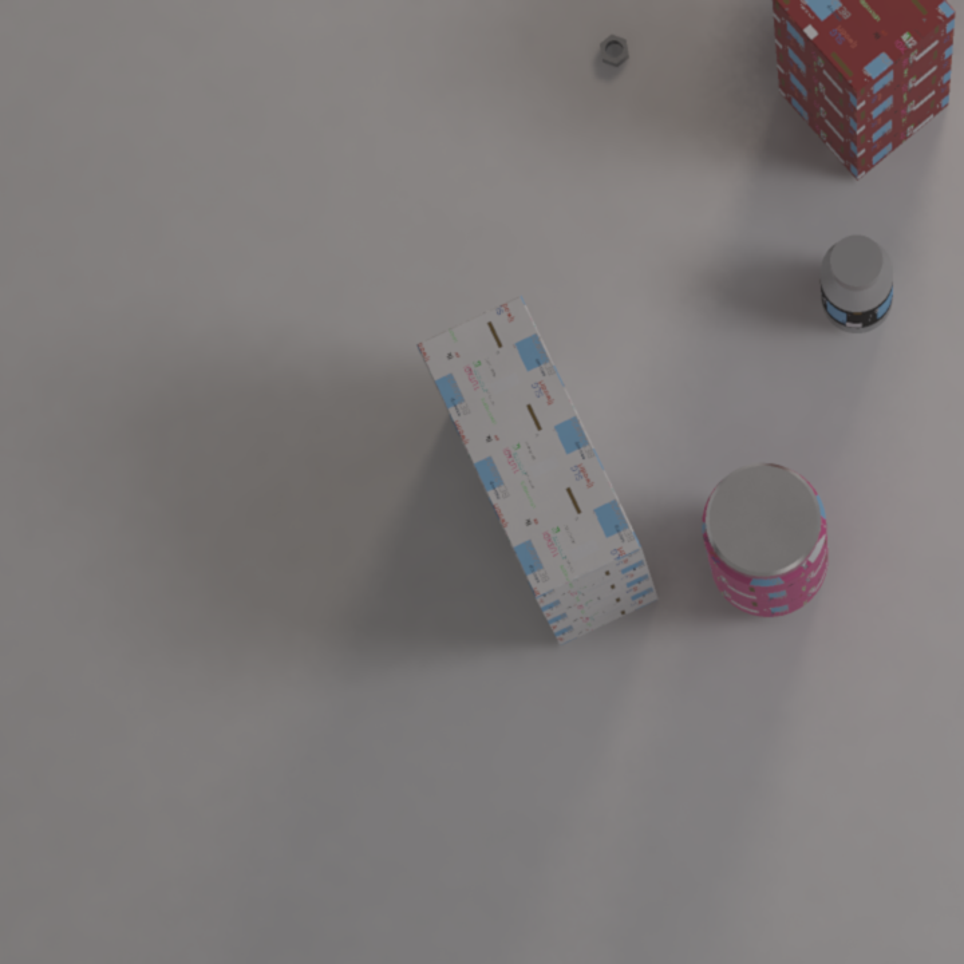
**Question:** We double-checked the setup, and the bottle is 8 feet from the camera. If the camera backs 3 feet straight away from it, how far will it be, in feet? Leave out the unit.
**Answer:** 11

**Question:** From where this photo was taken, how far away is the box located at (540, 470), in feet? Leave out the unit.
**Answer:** 7.6

